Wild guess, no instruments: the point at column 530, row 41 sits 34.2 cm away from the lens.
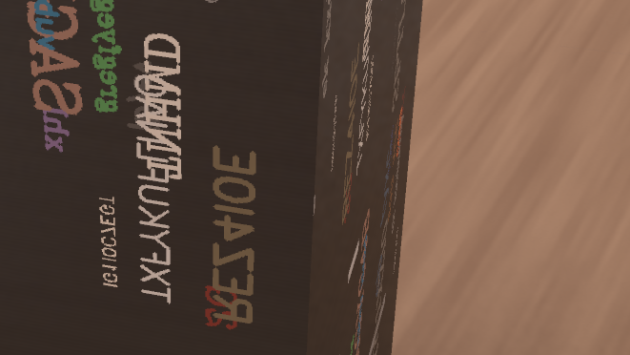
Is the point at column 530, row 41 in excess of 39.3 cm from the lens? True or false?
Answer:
True
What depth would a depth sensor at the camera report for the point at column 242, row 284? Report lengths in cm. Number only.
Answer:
18.1
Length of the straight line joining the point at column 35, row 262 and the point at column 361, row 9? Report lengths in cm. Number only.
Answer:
4.9
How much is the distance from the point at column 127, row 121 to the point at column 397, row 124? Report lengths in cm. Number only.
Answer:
8.8
